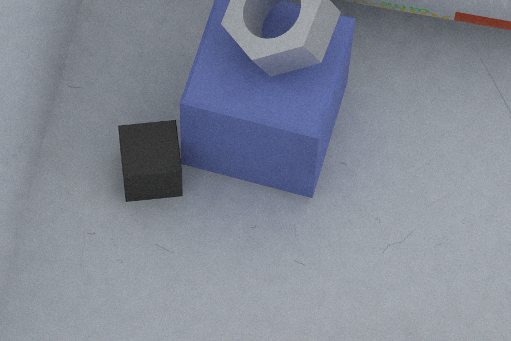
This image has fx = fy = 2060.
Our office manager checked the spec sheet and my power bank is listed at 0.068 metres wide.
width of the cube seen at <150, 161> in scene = 0.02 metres
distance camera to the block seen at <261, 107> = 0.696 metres
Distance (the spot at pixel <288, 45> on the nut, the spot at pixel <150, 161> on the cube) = 0.071 metres
